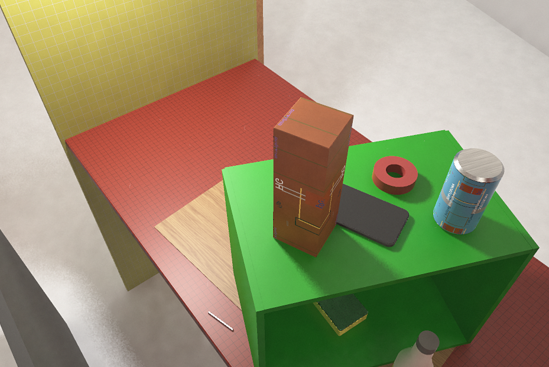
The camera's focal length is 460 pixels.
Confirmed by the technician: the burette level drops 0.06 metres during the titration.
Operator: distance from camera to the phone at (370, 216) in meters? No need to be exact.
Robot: ~0.71 metres
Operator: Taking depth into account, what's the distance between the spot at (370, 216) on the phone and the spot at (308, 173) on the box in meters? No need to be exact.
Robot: ~0.2 metres
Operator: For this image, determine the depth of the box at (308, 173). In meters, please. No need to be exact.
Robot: ~0.56 metres
